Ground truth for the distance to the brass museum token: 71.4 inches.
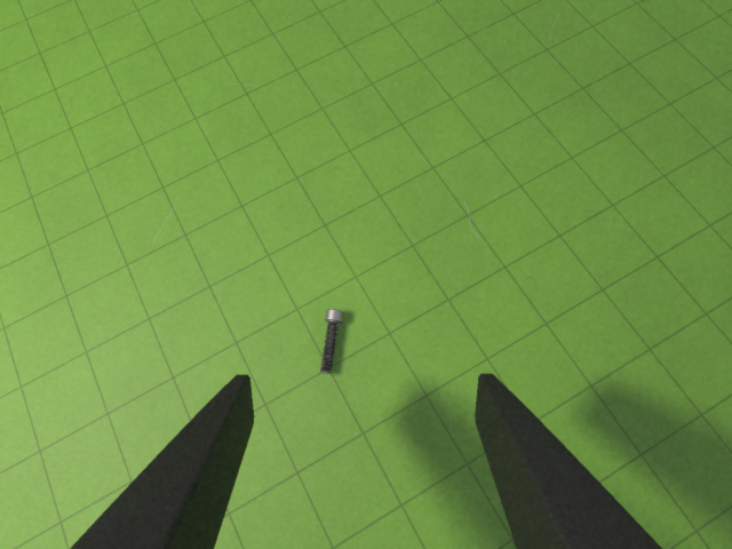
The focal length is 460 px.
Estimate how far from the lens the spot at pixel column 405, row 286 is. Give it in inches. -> About 8 inches.
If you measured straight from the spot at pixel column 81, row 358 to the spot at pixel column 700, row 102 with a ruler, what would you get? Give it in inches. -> About 12.3 inches.
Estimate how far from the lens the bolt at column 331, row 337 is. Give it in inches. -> About 7.6 inches.
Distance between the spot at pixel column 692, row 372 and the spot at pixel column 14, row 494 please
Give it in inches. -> About 10.8 inches.
